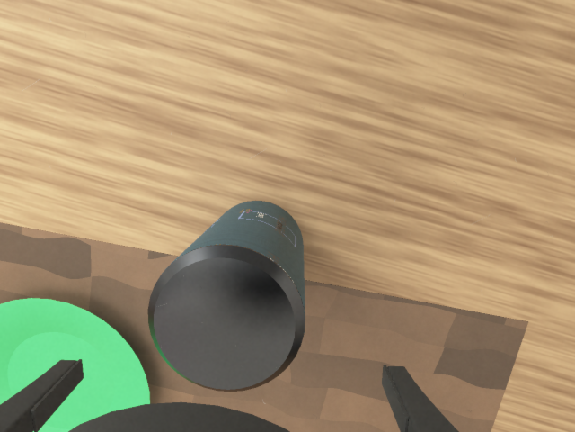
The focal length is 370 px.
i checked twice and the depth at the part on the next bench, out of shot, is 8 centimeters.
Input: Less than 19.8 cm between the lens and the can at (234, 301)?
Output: Yes
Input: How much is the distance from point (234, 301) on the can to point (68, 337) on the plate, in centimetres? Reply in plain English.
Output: A straight line from point (234, 301) on the can to point (68, 337) on the plate would be 21.1 cm long.
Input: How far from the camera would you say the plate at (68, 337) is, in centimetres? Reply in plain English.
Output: The range from the camera to the plate at (68, 337) is 28.6 cm.
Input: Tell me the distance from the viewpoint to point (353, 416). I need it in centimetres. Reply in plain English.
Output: The camera sees point (353, 416) at a depth of 29.5 cm.
